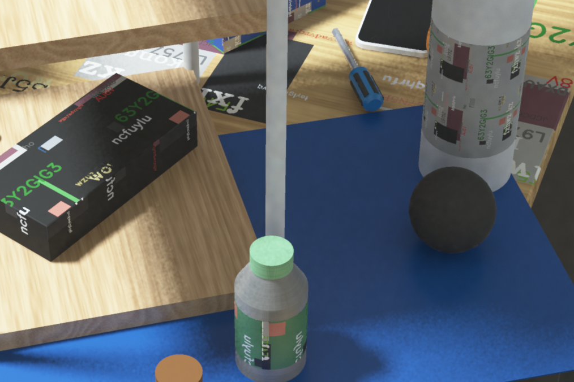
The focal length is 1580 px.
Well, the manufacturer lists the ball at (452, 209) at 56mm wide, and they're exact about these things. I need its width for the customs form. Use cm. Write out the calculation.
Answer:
True size ≈ 5.6 cm (as stated)
No estimate is needed, so the answer is 5.6 cm.
